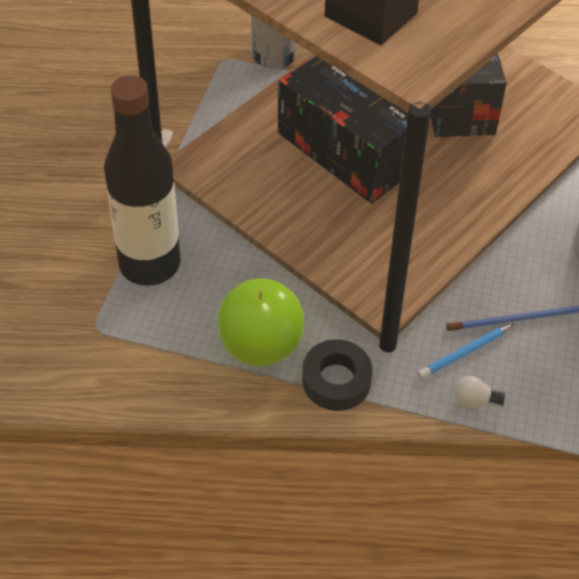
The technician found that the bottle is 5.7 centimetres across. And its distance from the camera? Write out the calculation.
Real span ≈ 5.7 cm (as stated)
Edges: (107, 185), (172, 175)
Span in pixels = √((172 − 107)² + (185 − 175)²) = 66 px
Focal length ≈ 1150 px
Distance from the camera = focal length × real span ÷ span in pixels = 1150 × 5.7 ÷ 66 = 99.3 cm
